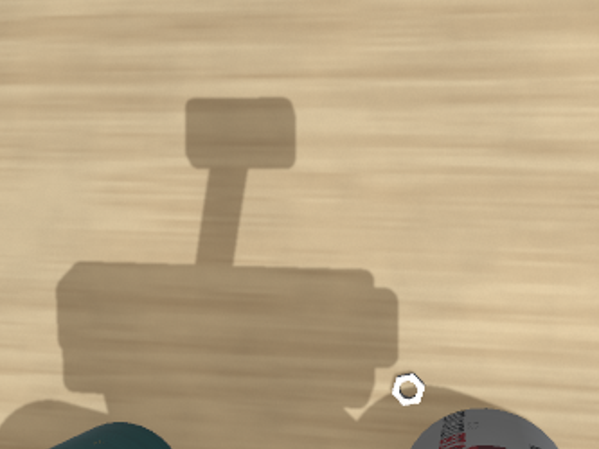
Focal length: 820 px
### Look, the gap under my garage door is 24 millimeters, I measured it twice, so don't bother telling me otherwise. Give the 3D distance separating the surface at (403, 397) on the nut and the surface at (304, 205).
98 millimeters

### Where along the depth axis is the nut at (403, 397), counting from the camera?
360 millimeters

